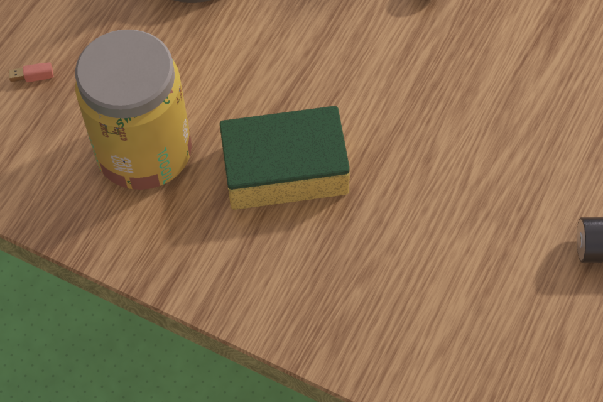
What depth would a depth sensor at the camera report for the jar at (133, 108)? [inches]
The camera is 34.6 inches from the jar at (133, 108).
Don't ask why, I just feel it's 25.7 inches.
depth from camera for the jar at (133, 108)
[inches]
Around 34.6 inches.
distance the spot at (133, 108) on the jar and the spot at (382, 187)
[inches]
8.2 inches or so.
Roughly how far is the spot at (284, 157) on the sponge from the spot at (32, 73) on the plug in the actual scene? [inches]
8.9 inches or so.
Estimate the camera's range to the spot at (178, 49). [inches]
Depth: 40.9 inches.
